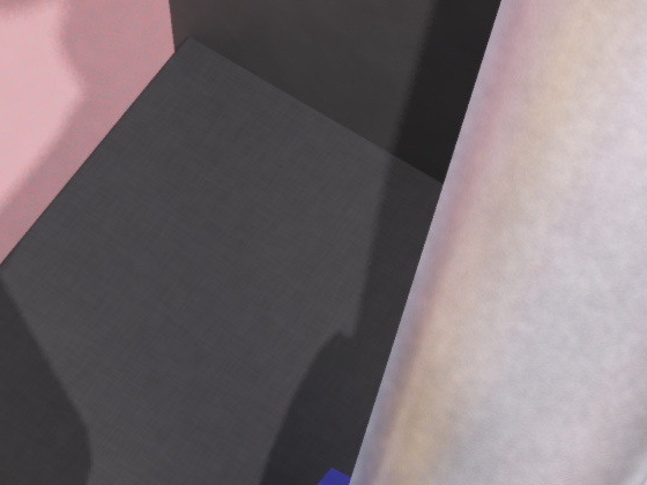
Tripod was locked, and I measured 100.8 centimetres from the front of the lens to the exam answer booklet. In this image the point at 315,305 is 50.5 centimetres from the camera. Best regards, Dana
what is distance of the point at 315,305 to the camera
50.5 centimetres.
